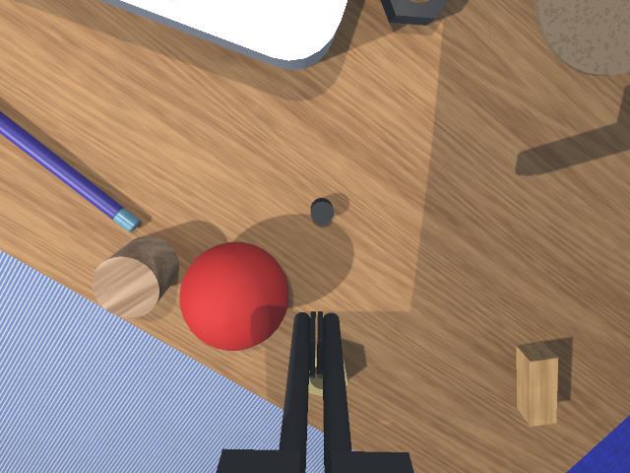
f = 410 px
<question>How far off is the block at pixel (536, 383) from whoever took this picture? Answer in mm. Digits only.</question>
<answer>296</answer>
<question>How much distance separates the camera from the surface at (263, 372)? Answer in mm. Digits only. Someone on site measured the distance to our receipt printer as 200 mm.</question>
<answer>314</answer>
